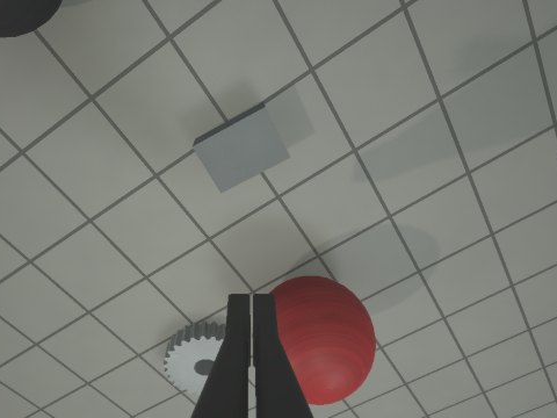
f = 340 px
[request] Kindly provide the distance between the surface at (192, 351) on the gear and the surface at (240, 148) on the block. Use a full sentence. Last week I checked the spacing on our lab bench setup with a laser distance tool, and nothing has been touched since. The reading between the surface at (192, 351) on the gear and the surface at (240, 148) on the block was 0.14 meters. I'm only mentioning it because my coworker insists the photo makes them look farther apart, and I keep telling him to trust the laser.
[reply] A string stretched from the surface at (192, 351) on the gear to the surface at (240, 148) on the block would measure 0.14 meters.
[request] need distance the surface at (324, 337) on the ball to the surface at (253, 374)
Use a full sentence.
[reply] The Euclidean distance from the surface at (324, 337) on the ball to the surface at (253, 374) measures 0.116 meters.
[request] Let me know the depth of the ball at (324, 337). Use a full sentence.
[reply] The ball at (324, 337) sits 0.166 meters from the camera.
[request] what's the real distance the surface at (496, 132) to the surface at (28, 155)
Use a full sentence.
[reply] From the surface at (496, 132) to the surface at (28, 155) it is 0.247 meters.
